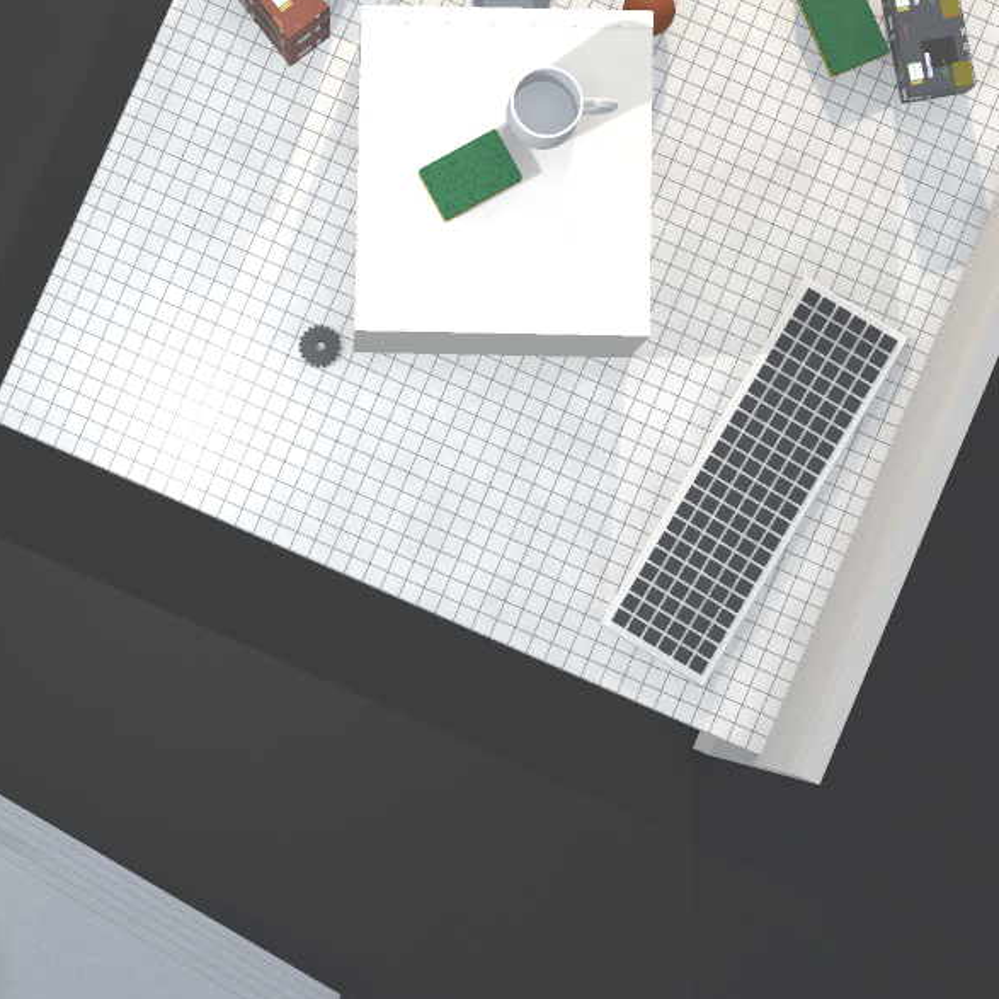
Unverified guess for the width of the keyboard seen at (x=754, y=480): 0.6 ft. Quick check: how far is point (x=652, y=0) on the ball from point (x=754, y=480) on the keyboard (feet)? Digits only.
1.7

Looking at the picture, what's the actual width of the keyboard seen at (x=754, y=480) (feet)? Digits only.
0.4

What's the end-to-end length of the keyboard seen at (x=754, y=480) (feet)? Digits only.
1.4

